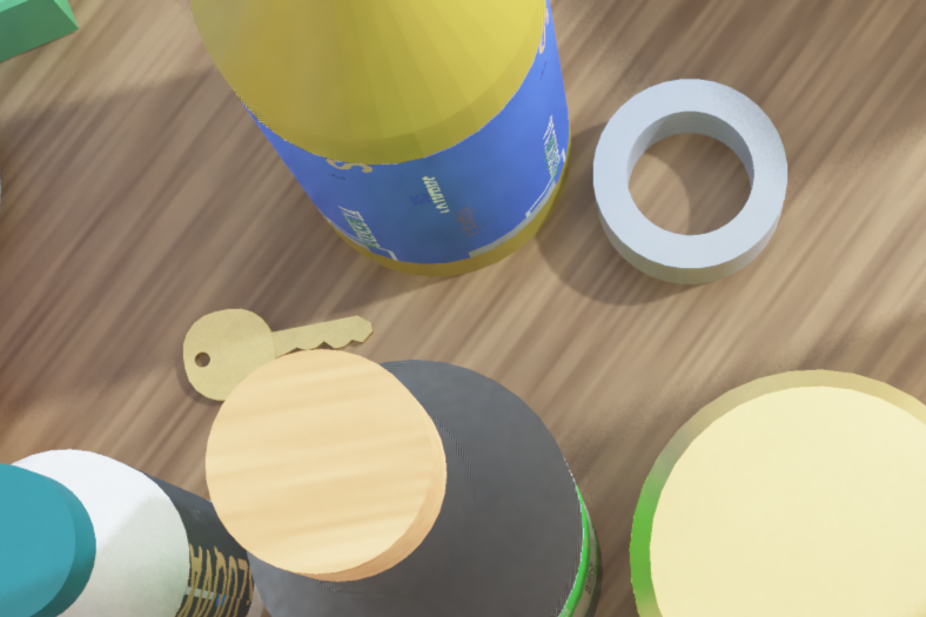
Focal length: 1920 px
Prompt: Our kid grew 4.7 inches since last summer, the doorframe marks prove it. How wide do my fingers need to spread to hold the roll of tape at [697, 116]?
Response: The roll of tape at [697, 116]: about 1.9 inches.

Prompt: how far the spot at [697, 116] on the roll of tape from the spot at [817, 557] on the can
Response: Just about 6 inches.

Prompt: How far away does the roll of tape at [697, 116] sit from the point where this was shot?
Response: It's 19.1 inches away.

